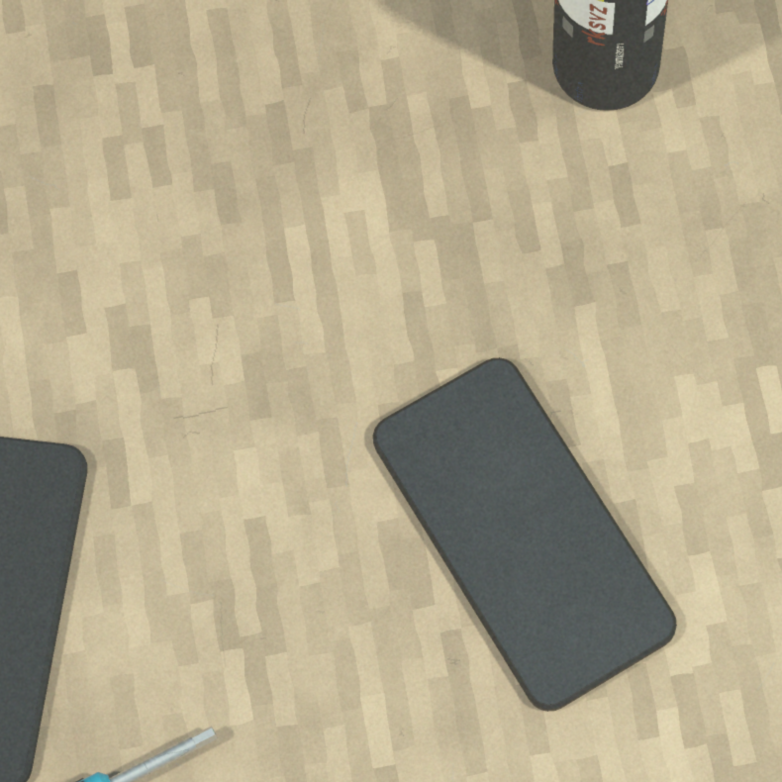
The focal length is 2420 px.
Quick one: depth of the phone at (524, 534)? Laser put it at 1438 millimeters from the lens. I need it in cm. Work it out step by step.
Distance from the camera ~ 143.8 cm (from the question)
So the depth is 143.8 cm.
